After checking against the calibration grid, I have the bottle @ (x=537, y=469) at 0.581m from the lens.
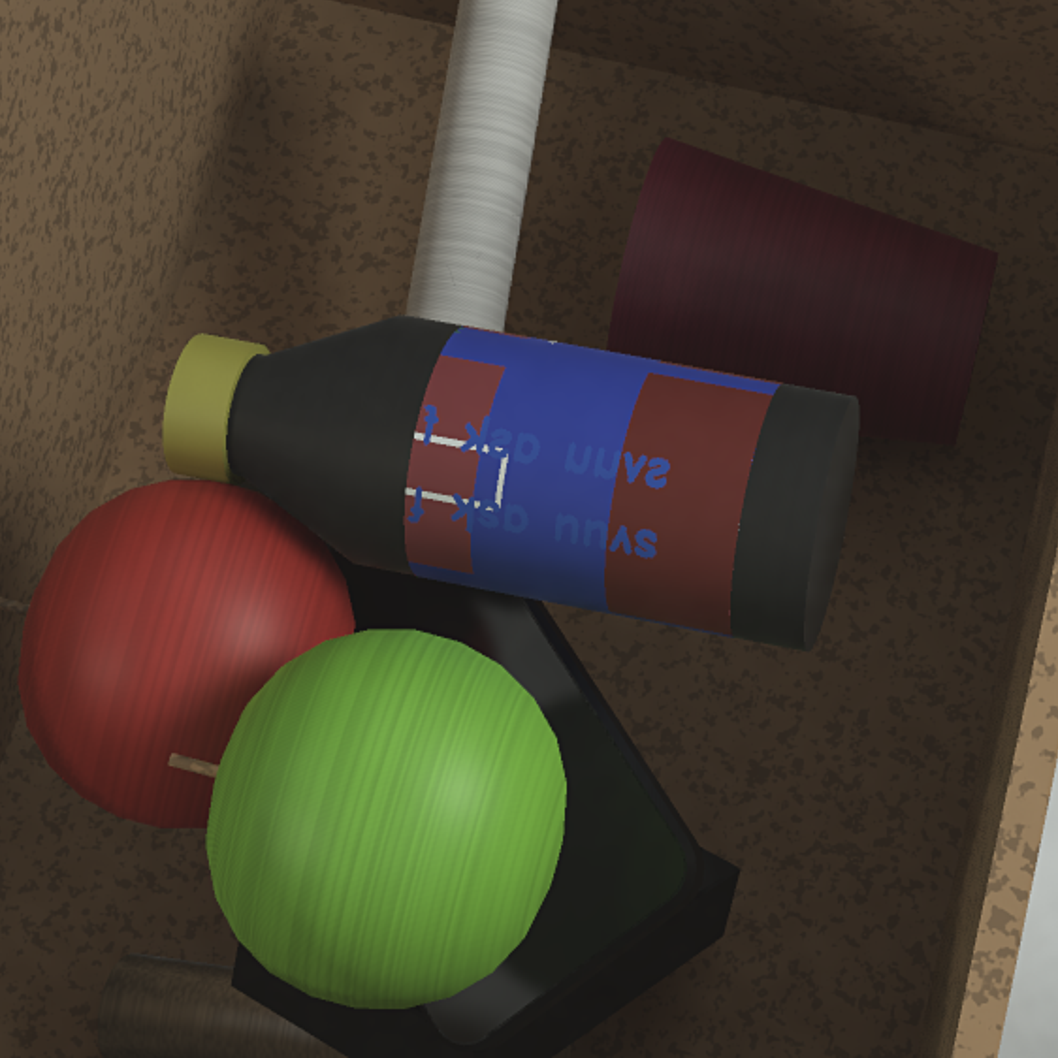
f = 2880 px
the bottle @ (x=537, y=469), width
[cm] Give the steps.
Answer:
Distance from the camera = 58.1 cm (from the question)
Edge pixels: (482, 587), (529, 337)
Size in pixels = sqrt((529 - 482)**2 + (587 - 337)**2) = 254 px
Actual size = distance from the camera * size in pixels / focal length = 58.1 * 254 / 2880 = 5.1 cm
